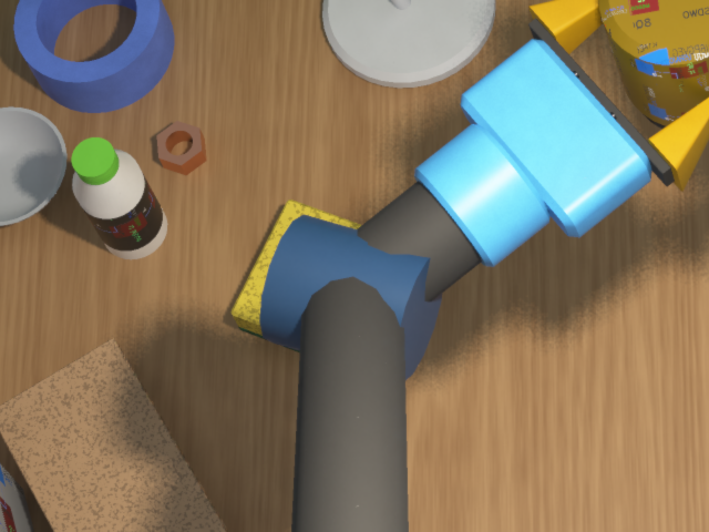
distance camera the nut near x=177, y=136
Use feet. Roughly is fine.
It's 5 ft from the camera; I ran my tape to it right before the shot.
5 ft
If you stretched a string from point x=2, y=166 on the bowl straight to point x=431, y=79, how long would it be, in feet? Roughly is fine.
1 ft
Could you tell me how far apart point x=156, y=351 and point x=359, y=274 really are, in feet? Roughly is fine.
1 ft
